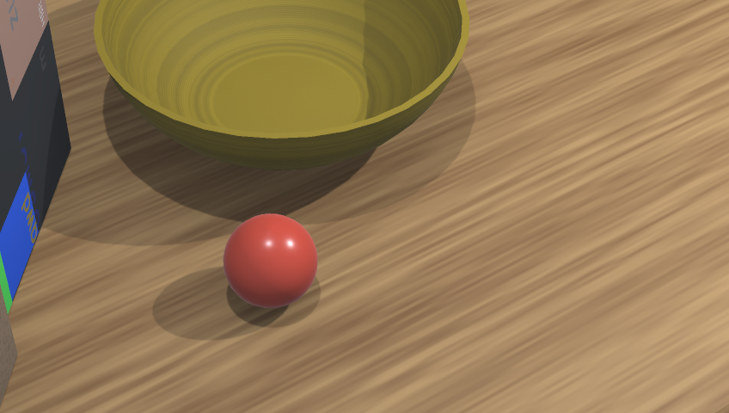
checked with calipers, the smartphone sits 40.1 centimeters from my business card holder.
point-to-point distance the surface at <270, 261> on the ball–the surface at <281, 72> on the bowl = 14 centimeters.
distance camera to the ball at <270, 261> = 46.7 centimeters.
